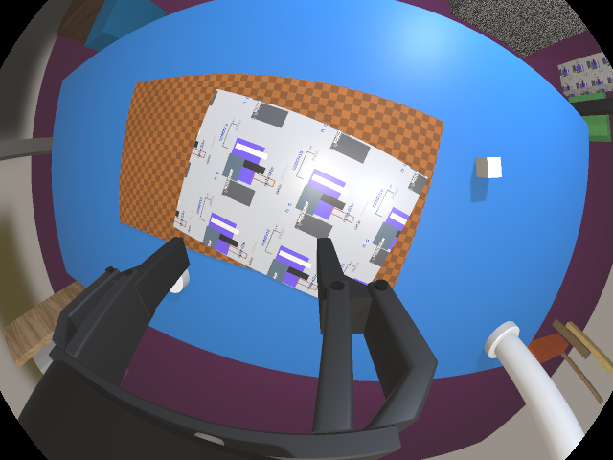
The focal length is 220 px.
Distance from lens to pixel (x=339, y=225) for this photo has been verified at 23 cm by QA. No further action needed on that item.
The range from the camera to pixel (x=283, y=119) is 21 cm.
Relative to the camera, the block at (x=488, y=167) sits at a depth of 17 cm.
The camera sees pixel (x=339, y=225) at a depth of 23 cm.
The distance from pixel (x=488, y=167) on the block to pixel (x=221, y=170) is 30 cm.
